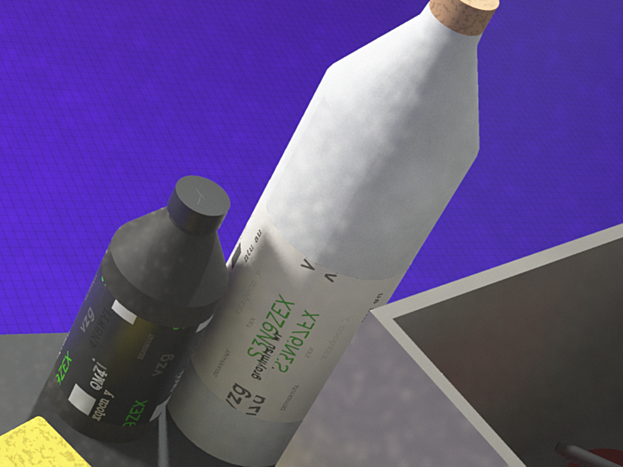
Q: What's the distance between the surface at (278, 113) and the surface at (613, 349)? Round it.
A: Straight line: 140 centimeters.
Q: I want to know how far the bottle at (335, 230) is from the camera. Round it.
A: The depth is 84 centimeters.
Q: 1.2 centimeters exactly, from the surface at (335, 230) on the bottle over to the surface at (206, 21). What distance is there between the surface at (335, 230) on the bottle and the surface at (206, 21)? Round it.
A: Roughly 167 centimeters. The 1.2 centimeters figure must have the wrong number or unit.
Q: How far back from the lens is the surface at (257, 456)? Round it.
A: Depth: 95 centimeters.
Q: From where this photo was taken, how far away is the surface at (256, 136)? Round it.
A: 231 centimeters, roughly.
